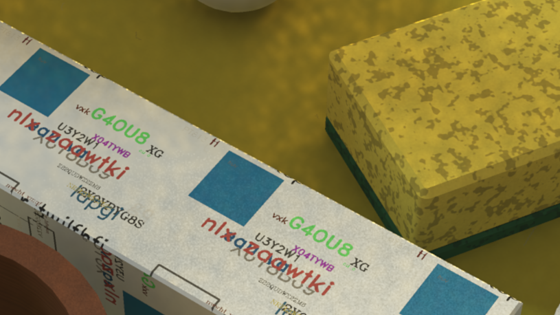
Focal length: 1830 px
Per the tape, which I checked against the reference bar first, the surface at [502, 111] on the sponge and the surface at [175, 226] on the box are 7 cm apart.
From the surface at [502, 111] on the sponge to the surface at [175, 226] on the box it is 7 cm.
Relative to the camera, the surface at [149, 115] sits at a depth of 35.5 cm.
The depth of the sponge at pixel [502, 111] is 36 cm.
